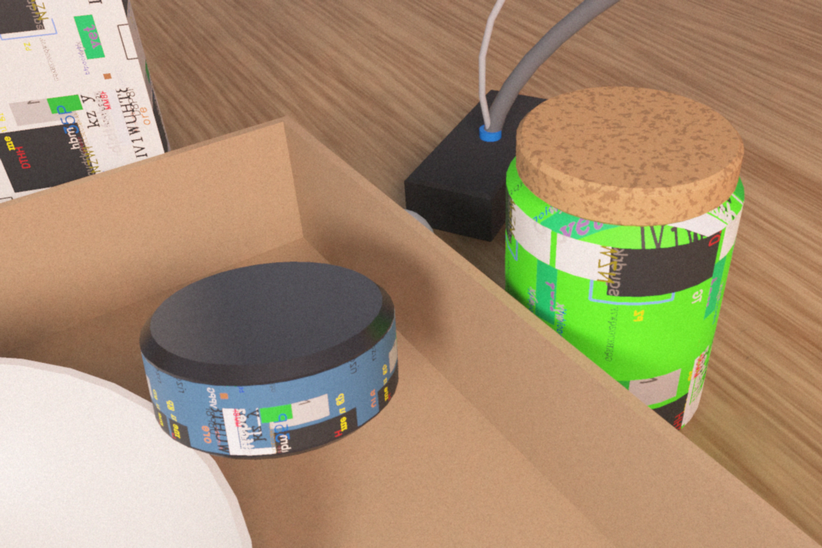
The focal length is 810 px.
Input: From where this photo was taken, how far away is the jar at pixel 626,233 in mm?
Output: 270 mm
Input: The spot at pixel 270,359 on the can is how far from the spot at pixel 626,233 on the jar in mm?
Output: 121 mm
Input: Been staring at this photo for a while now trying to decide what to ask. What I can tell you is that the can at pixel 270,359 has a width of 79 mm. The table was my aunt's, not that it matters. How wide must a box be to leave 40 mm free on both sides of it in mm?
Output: 159 mm
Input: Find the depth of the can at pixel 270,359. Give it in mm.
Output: 245 mm
